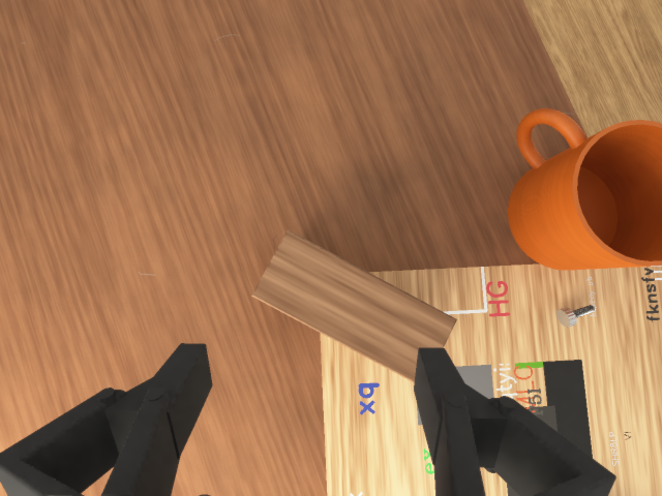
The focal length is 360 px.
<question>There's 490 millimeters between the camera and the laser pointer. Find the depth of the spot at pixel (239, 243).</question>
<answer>287 millimeters</answer>
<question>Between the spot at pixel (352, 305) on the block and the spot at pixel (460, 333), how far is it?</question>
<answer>118 millimeters</answer>
